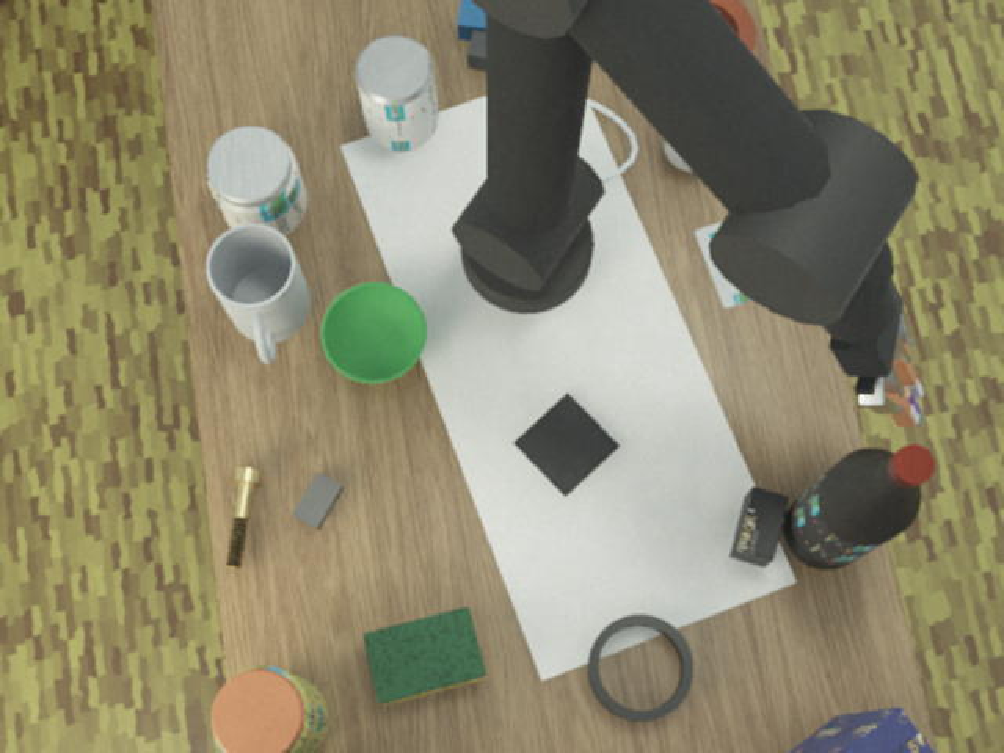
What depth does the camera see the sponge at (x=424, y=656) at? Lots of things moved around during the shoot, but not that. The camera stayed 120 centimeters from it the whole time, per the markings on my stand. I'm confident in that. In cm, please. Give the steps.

Distance = 120.0 cm, as given
No estimate is needed, so the answer is 120.0 cm.
